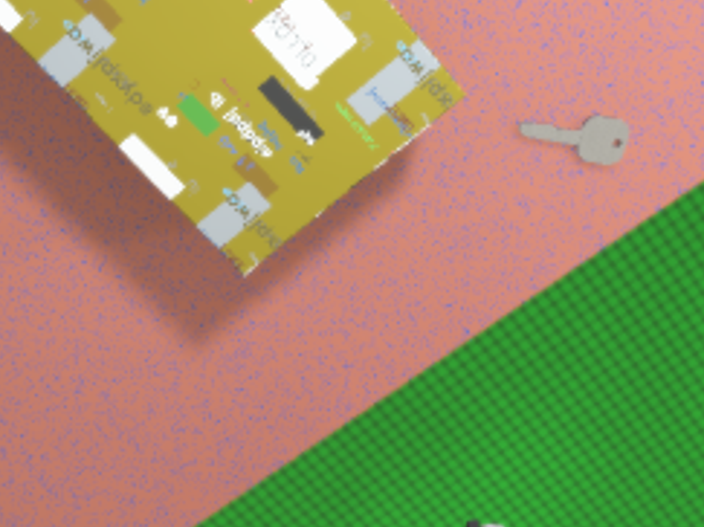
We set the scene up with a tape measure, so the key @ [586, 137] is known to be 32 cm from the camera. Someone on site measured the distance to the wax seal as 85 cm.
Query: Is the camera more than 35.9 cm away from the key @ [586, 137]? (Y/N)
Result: N
